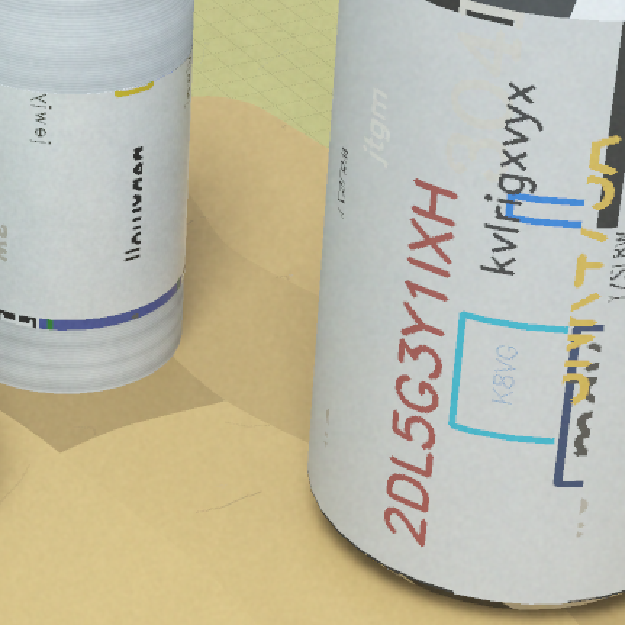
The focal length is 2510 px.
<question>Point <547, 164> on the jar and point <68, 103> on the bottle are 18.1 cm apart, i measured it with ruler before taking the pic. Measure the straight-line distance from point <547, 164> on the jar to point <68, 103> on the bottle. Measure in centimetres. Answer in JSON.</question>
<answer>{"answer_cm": 18.1}</answer>
